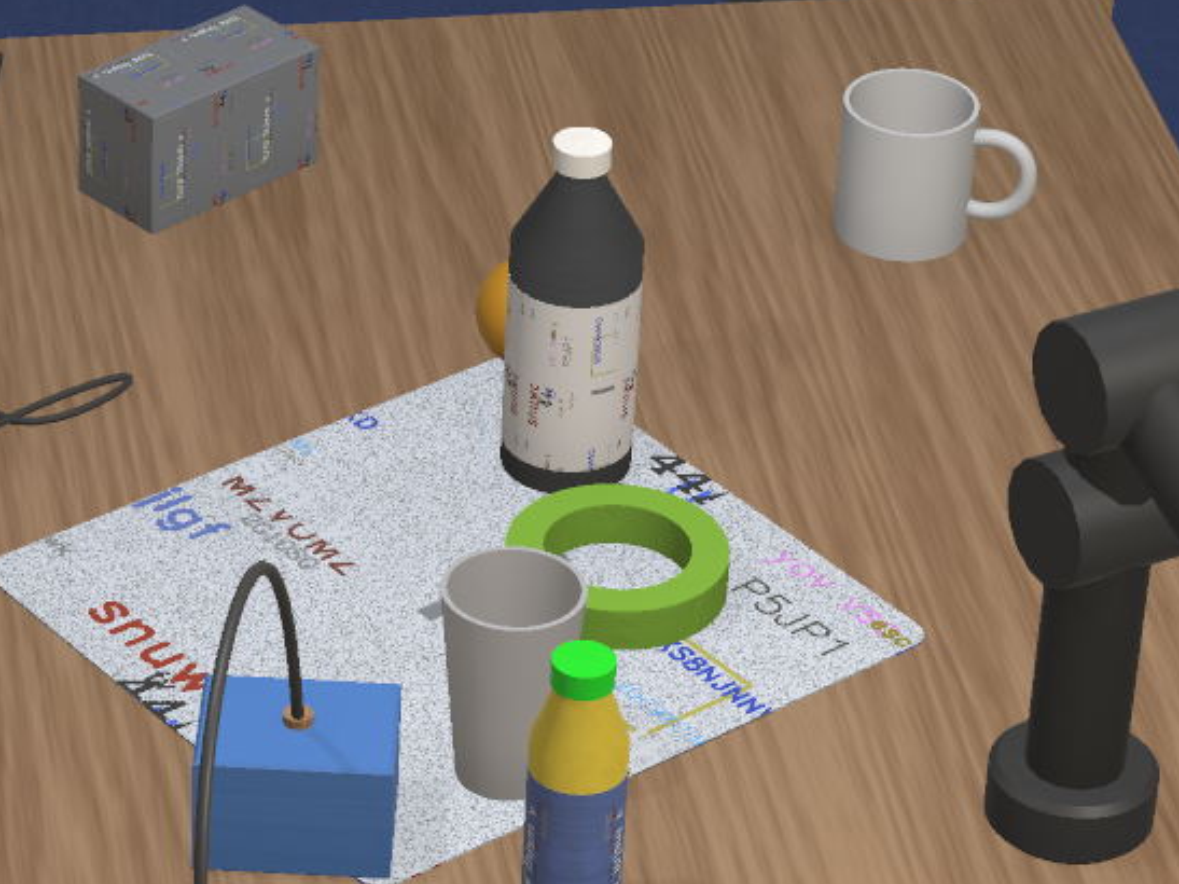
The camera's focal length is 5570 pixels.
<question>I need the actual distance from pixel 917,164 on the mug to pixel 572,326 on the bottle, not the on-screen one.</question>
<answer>0.32 m</answer>
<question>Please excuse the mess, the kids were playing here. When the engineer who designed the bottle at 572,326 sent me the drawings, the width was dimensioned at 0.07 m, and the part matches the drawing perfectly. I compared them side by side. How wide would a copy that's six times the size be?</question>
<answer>Going by the figure you gave, it's 0.42 m.</answer>
